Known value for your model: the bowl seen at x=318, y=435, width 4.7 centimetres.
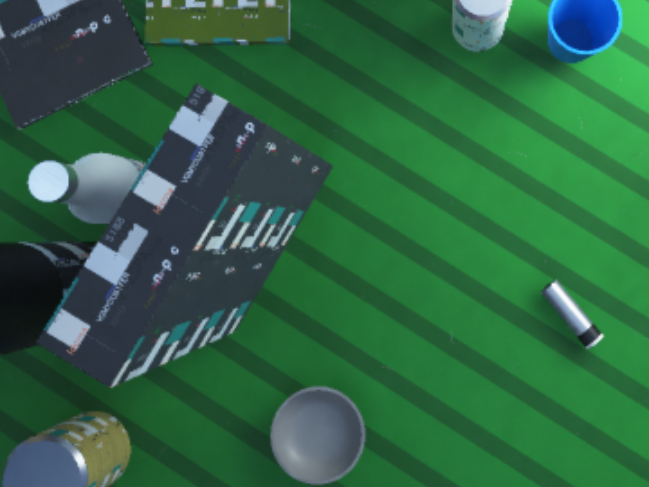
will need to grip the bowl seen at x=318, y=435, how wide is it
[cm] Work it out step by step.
Real span ≈ 4.7 cm (given)
There's nothing to calculate: the width is 4.7 cm.
